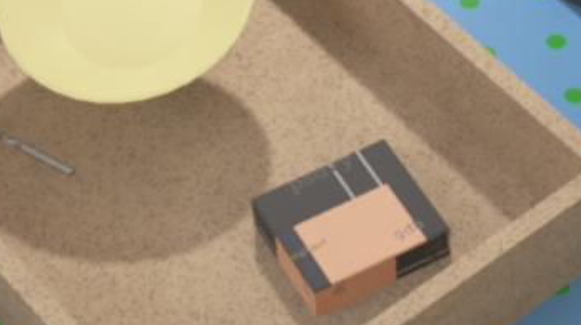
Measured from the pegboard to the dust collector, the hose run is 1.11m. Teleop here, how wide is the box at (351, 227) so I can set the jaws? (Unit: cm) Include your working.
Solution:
Distance ≈ 126.1 cm
Edge pixels: (279, 260), (422, 192)
Span in the image = √((422 - 279)² + (260 - 192)²) = 158 px
Focal length ≈ 2210 px
True span = distance × span in the image / focal length = 126.1 × 158 / 2210 = 9.0 cm
